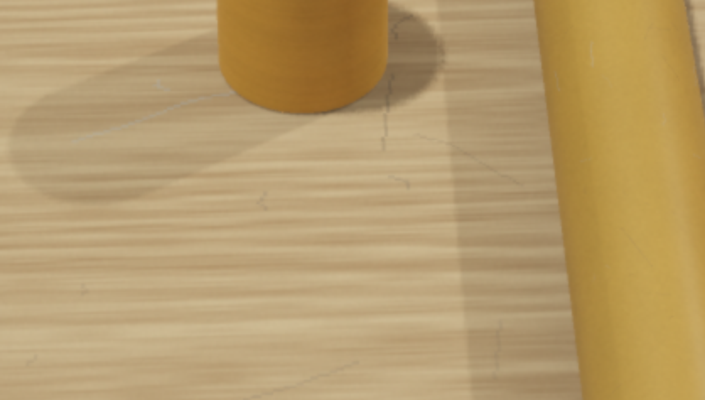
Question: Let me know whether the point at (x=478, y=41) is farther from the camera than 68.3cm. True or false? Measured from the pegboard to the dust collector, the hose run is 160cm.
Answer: false

